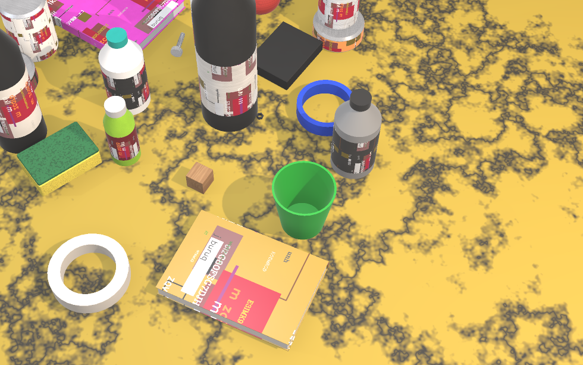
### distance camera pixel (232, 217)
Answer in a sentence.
It's about 1306 millimetres away.

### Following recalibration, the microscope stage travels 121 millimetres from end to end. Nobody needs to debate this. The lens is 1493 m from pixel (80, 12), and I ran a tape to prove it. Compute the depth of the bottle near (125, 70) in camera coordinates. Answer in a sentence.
Its depth is about 1314 millimetres.

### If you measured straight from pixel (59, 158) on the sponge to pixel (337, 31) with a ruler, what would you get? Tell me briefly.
Close to 486 millimetres.

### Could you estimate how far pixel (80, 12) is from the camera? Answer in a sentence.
1493 m can't be right. It looks like about 1493 millimetres.

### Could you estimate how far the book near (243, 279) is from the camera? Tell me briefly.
1228 millimetres, roughly.

